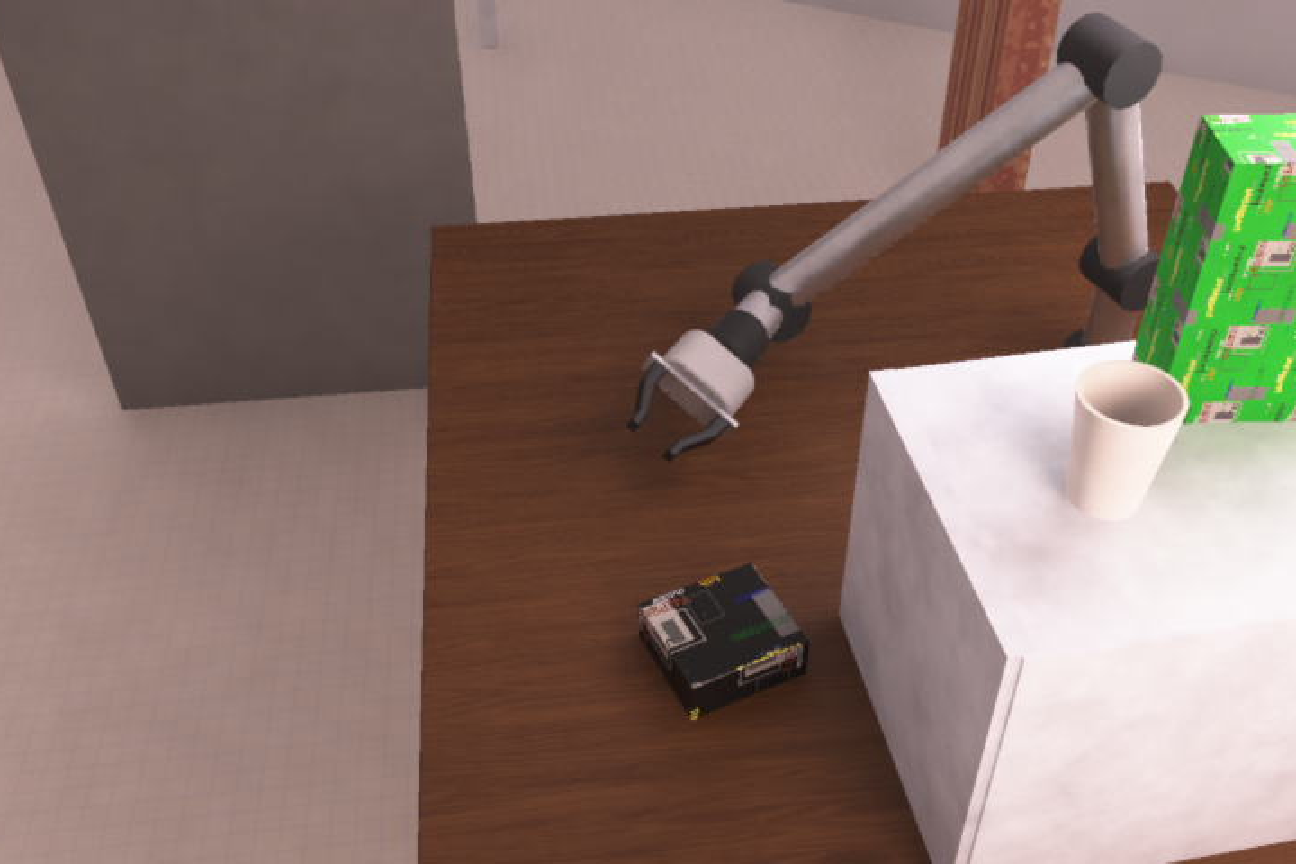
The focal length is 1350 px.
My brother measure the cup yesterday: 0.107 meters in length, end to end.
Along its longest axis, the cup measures 0.107 meters.
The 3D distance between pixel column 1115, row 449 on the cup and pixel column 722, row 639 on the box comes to 0.408 meters.
